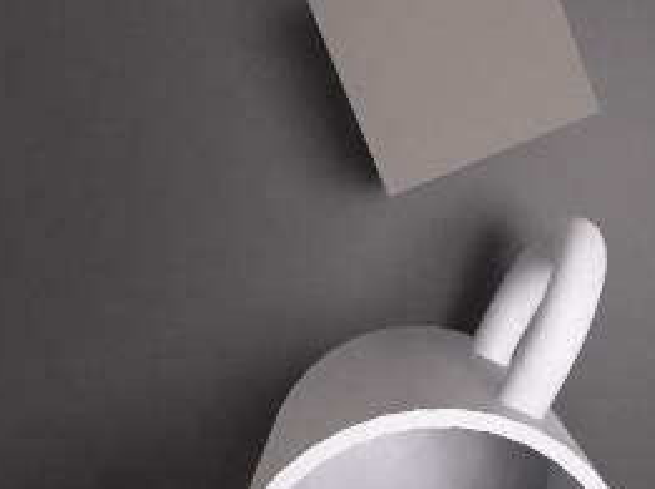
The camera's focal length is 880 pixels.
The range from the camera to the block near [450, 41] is 0.17 m.
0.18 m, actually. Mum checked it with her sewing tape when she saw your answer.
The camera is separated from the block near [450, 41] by 0.18 m.
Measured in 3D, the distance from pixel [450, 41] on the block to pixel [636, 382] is 0.11 m.
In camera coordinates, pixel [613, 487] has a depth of 0.24 m.
